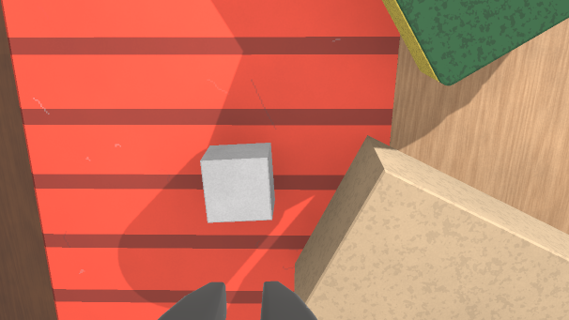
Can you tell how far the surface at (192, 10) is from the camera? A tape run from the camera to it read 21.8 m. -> That 21.8 m doesn't fit this picture. I'd estimate 21.8cm.
